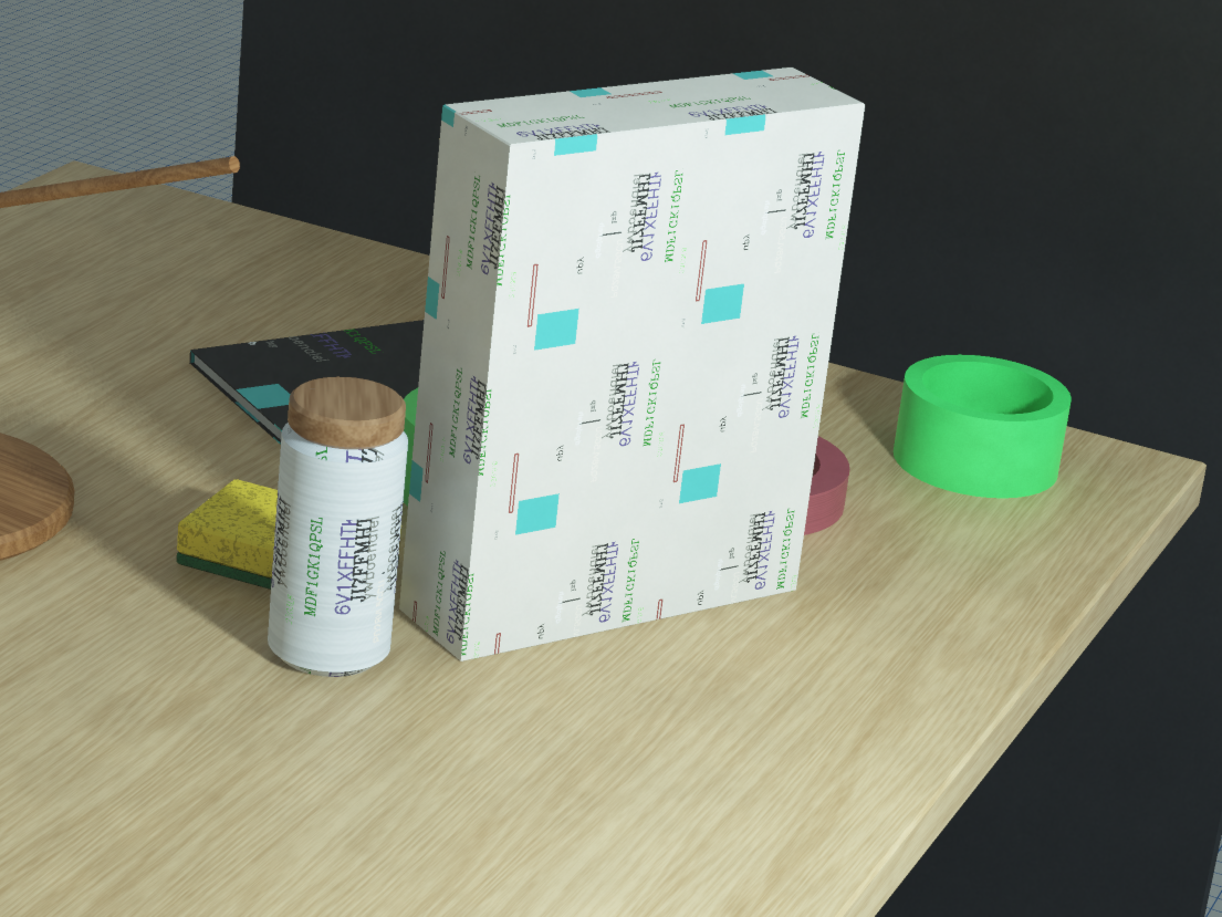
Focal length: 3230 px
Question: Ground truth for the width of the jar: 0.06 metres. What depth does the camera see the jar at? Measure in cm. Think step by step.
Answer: True size ≈ 6.0 cm (given)
Opposite edges: (275, 522), (400, 531)
Size in the image = √((400 − 275)² + (531 − 522)²) = 125 px
Distance = focal length × true size ÷ size in the image = 3230 × 6.0 ÷ 125 = 155.0 cm
